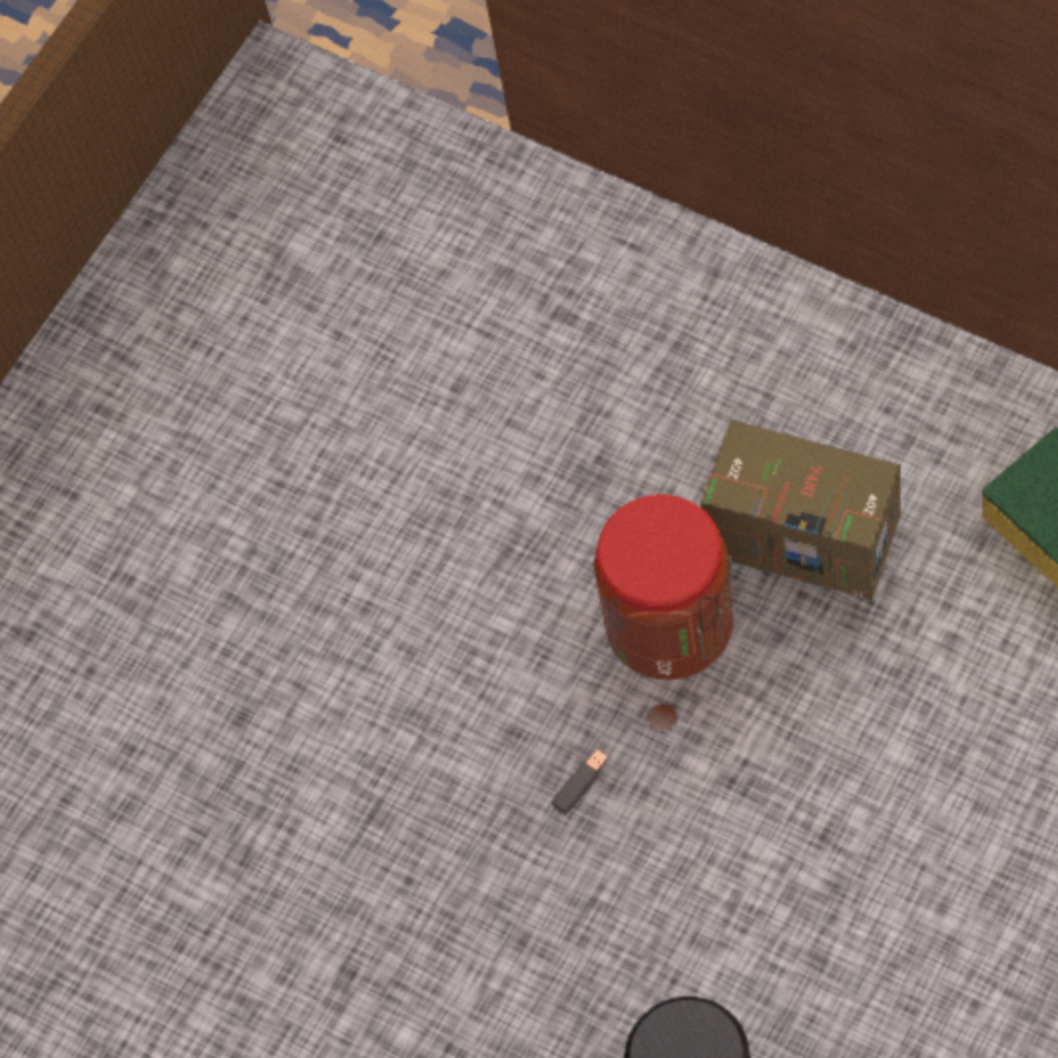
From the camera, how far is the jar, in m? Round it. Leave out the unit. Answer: 2.1
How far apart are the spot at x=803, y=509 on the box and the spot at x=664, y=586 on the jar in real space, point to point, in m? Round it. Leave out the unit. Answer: 0.1
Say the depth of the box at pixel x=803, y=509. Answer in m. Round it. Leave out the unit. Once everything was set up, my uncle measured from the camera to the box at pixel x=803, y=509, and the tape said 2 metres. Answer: 2
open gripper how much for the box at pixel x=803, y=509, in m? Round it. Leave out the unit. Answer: 0.1
